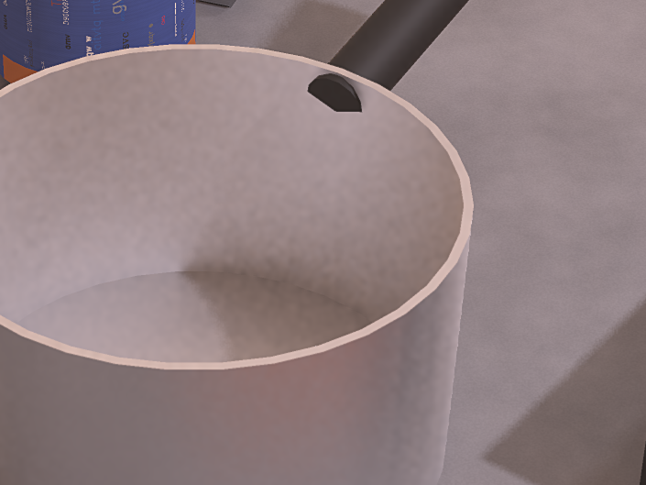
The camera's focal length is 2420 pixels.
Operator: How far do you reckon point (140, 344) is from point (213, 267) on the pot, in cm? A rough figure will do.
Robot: 5 cm
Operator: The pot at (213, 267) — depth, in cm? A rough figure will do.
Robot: 85 cm
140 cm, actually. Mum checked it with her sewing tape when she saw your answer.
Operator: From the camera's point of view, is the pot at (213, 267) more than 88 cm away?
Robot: yes
